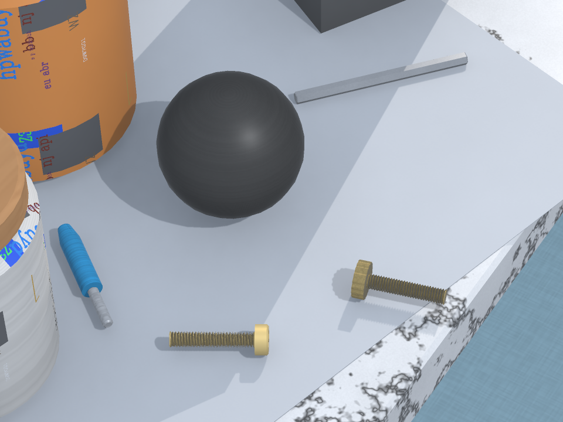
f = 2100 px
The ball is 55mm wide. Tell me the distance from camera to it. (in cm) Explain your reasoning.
Real span = 5.5 cm (your figure)
Edge pixels: (156, 144), (304, 144)
Span in the image = 304 - 156 = 148 px
Depth = focal length * real span / span in the image = 2100 * 5.5 / 148 = 78.0 cm
